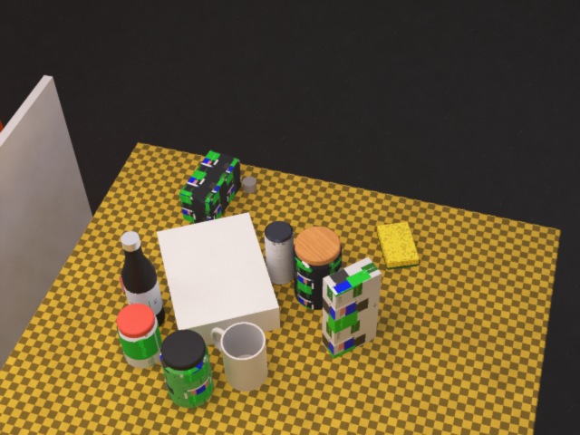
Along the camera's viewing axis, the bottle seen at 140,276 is 1.5 meters out.
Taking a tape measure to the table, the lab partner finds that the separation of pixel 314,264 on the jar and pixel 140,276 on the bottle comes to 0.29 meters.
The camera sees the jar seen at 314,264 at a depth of 1.47 meters.
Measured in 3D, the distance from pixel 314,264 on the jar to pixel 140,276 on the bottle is 0.29 meters.
